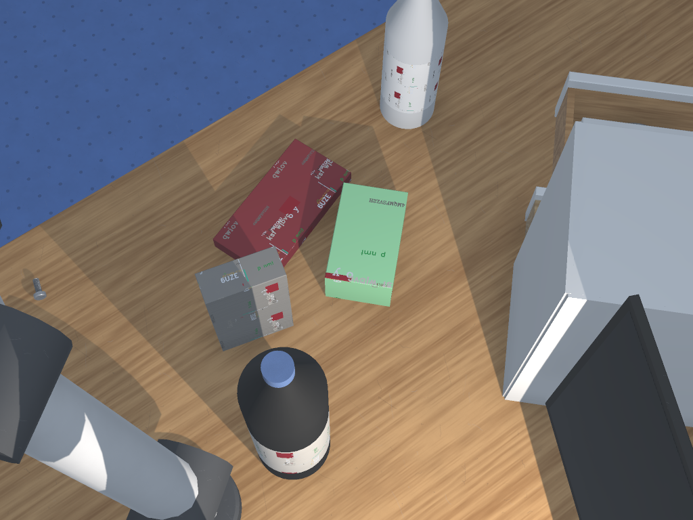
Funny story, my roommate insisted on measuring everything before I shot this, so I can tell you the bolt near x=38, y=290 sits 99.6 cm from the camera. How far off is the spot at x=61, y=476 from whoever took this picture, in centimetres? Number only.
92.7
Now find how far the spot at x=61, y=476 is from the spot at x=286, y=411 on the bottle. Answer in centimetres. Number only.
32.3
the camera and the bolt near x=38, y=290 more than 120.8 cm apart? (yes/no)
No.
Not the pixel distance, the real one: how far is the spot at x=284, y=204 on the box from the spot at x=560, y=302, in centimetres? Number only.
40
